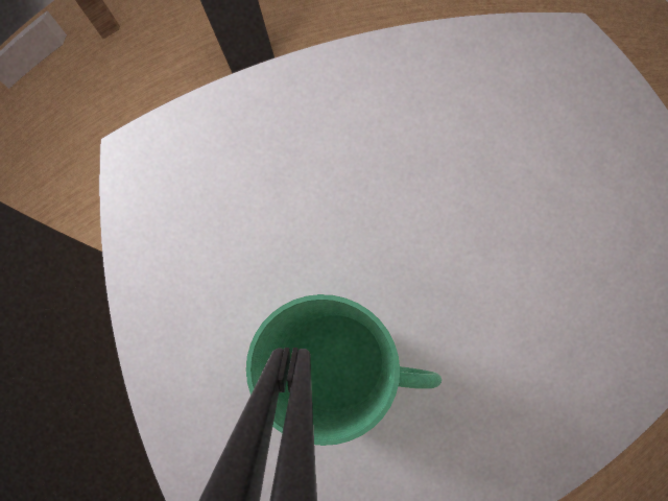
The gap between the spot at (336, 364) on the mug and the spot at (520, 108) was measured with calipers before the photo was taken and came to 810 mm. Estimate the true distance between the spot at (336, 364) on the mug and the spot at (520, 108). 810 mm
